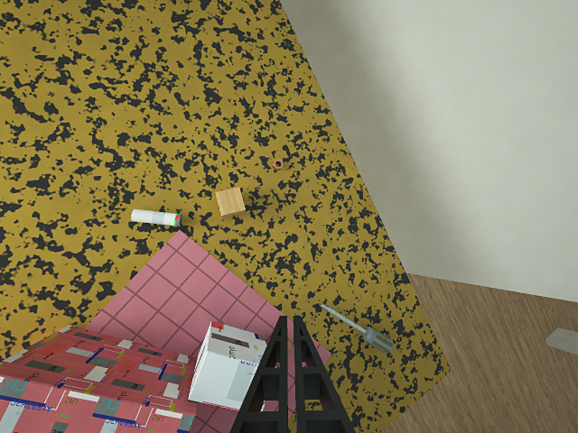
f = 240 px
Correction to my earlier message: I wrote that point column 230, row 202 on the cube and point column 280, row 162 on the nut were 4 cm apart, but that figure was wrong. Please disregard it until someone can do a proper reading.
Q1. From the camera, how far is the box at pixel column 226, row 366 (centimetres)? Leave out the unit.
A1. 21.2

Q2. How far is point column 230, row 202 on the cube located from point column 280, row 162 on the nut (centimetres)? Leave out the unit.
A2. 9.2

